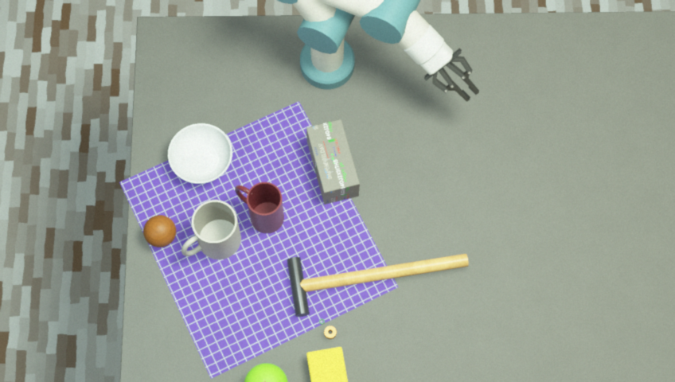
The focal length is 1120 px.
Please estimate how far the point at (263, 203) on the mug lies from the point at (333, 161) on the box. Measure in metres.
Taking depth into account, the point at (263, 203) on the mug and the point at (333, 161) on the box are 0.16m apart.

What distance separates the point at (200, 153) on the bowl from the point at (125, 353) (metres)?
Taking depth into account, the point at (200, 153) on the bowl and the point at (125, 353) are 0.42m apart.

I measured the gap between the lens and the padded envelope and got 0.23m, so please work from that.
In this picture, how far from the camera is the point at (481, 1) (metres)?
The point at (481, 1) sits 3.32m from the camera.

